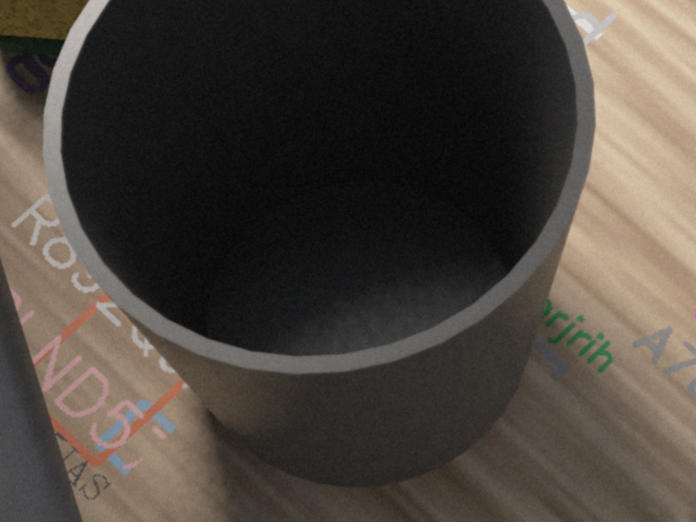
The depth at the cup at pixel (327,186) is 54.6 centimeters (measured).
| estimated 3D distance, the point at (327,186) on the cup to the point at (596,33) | 5.4 centimeters |
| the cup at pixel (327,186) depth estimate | 54.6 centimeters |
